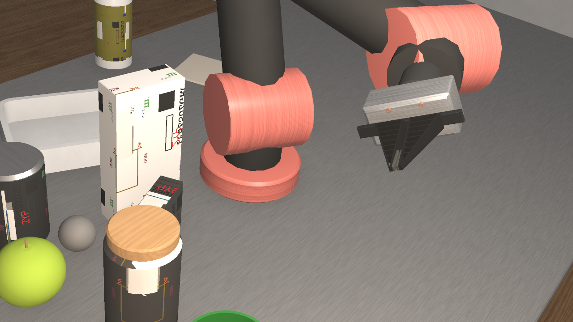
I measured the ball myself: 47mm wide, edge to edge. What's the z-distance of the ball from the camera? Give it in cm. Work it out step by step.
Actual size = 4.7 cm (your figure)
Opposite edges: (60, 224), (93, 241)
Apparent size = √((93 - 60)² + (241 - 224)²) = 37 px
Focal length ≈ 670 px
Depth = focal length · actual size / apparent size = 670 · 4.7 / 37 = 85.1 cm
